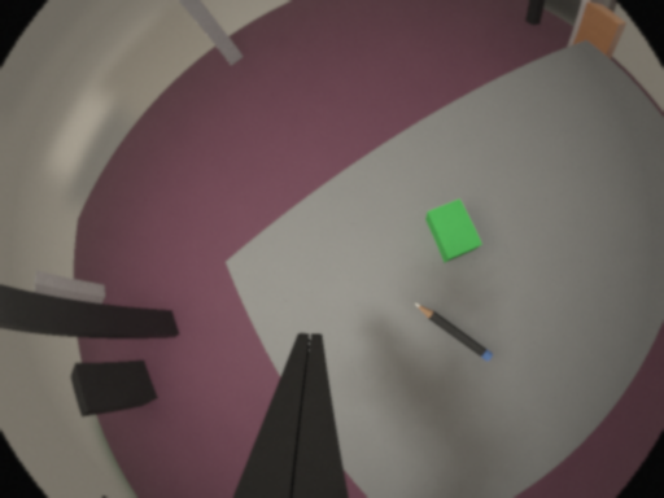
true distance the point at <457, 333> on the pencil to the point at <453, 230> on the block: 0.101 m
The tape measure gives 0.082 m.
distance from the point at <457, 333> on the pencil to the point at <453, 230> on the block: 0.082 m
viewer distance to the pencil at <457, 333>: 0.158 m
